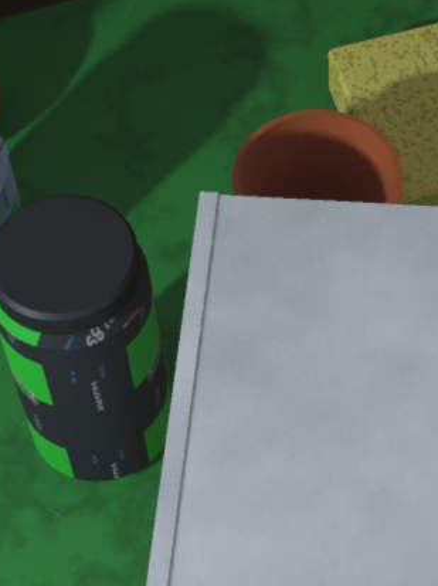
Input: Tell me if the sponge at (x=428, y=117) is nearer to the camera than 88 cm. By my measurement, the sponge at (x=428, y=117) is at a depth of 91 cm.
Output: No
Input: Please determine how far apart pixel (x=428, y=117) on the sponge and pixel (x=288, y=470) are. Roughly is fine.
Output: 43 cm
